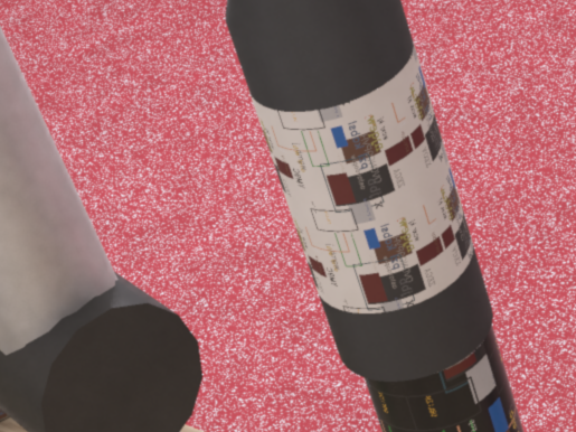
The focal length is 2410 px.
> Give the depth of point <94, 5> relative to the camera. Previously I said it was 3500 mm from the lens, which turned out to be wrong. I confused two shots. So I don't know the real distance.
around 4110 mm
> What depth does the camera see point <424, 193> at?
around 1070 mm
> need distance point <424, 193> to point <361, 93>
around 63 mm
